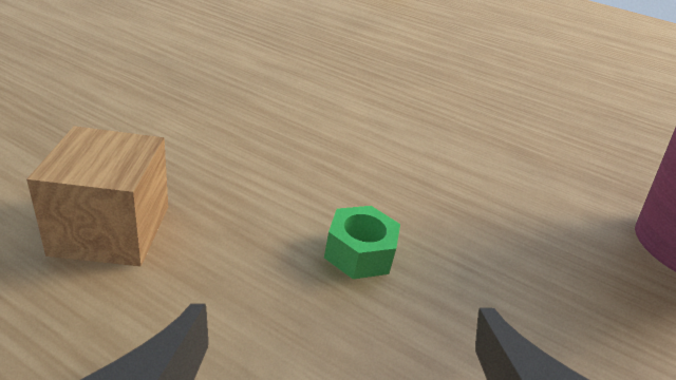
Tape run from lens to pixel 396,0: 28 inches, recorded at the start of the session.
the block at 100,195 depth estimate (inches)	8.8
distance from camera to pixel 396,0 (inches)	28
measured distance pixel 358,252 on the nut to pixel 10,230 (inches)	6.8
